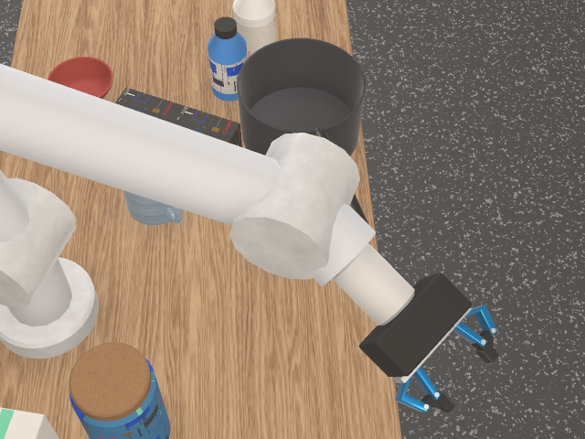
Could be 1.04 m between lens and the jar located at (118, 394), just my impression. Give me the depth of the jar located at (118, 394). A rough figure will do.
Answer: Roughly 0.81 m
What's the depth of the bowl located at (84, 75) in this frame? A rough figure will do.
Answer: Roughly 1.24 m
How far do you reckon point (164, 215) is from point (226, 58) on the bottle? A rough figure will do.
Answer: Roughly 0.24 m
